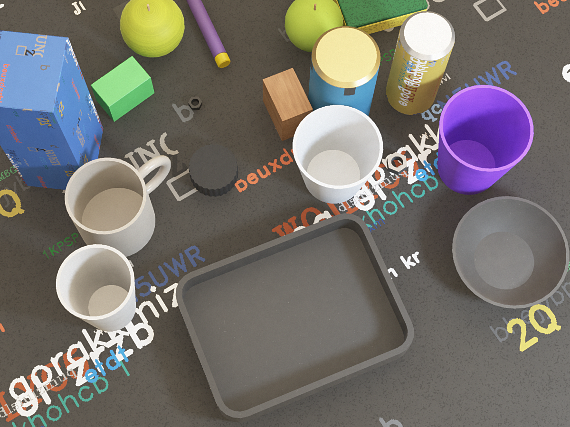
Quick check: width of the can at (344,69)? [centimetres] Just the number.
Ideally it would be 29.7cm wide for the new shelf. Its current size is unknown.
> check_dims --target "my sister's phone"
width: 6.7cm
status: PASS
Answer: 6.4
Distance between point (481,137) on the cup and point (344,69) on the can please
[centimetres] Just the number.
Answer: 18.6
